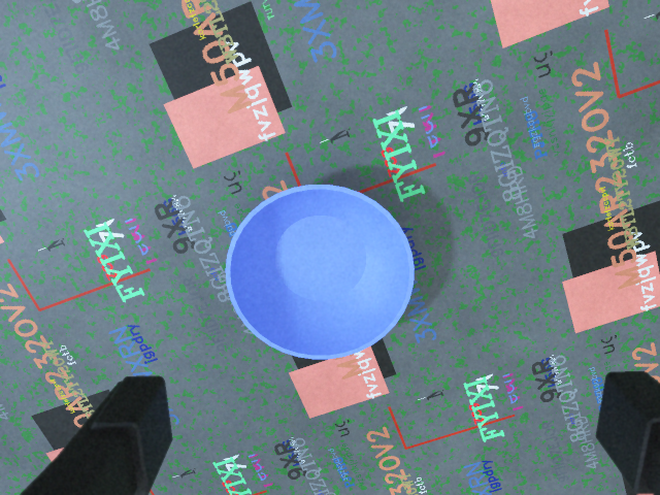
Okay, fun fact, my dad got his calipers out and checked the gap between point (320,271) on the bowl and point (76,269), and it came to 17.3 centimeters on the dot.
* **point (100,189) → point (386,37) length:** 21.2 centimeters
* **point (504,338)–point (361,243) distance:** 13.3 centimeters
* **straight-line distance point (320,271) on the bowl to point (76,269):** 17.3 centimeters
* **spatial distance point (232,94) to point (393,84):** 10.2 centimeters
